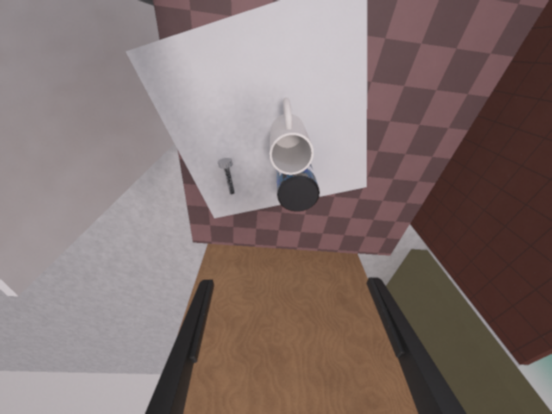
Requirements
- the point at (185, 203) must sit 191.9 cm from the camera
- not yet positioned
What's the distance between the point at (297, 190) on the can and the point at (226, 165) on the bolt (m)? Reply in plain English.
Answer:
Just about 0.157 meters.
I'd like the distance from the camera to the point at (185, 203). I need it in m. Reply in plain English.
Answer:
It's 1.596 meters away.
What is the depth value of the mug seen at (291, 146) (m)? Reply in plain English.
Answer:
The camera is 0.43 meters from the mug seen at (291, 146).
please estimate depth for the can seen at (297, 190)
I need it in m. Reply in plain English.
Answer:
Around 0.366 meters.
